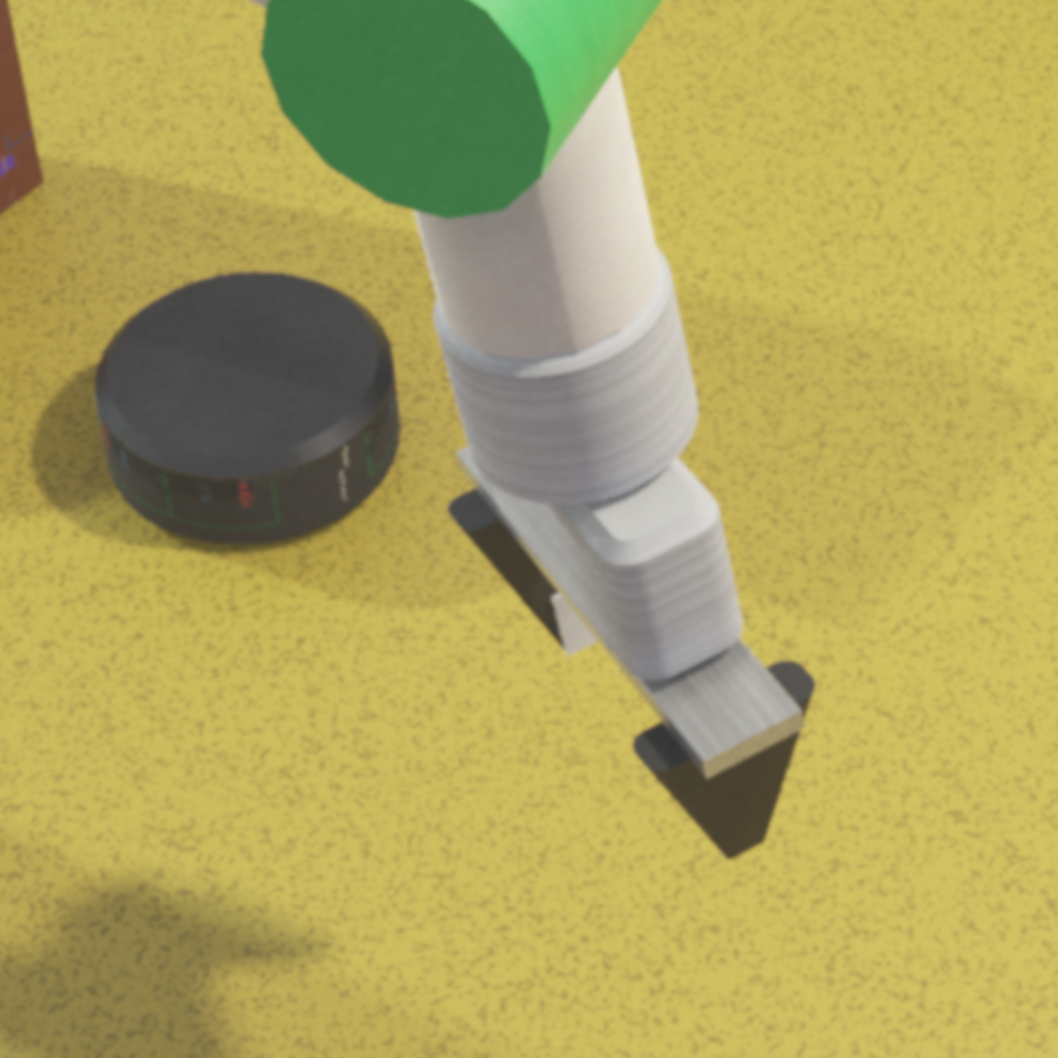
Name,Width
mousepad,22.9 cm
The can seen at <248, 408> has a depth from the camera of 93.6 cm.
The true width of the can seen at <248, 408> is 8.3 cm.
